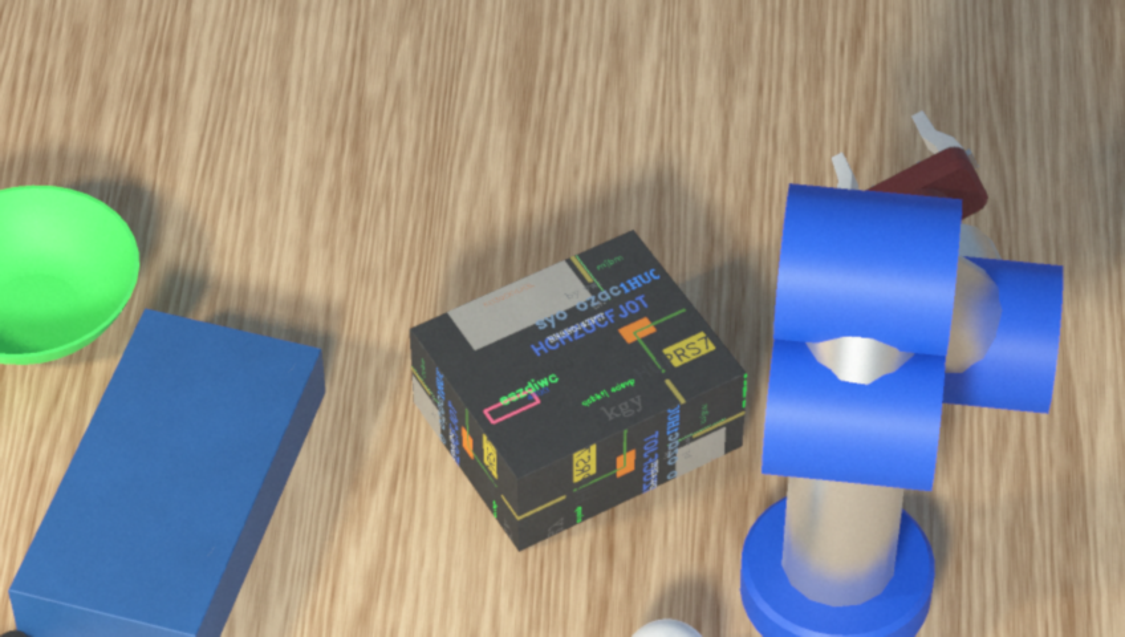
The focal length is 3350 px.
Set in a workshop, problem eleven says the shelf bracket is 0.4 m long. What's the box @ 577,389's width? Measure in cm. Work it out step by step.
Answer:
Distance: about 226.6 cm
Endpoints: (447, 448), (708, 325)
Span in the image = sqrt((708 - 447)^2 + (448 - 325)^2) = 289 px
True span = distance * span in the image / focal length = 226.6 * 289 / 3350 = 19.5 cm
